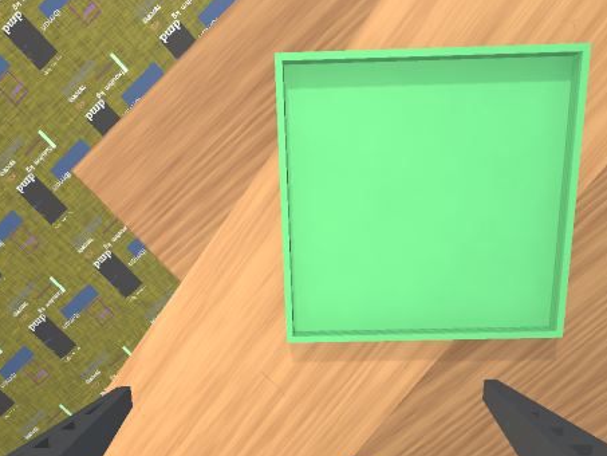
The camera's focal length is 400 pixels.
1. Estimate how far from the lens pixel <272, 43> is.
It's roughly 289 mm from the lens.
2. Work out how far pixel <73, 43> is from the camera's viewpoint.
Its depth is about 1126 mm.
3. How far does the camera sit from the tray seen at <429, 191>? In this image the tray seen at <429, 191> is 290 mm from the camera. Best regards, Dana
The answer is 290 mm.
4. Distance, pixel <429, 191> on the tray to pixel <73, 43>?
Straight line: 1179 mm.
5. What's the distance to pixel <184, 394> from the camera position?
It's 323 mm away.
